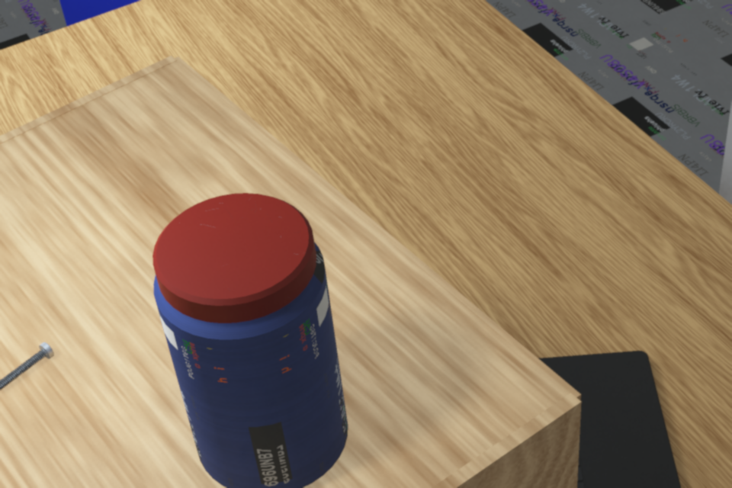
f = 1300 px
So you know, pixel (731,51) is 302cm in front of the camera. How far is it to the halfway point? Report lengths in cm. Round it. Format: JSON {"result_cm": 151}
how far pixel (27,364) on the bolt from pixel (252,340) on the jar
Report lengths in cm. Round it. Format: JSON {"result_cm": 19}
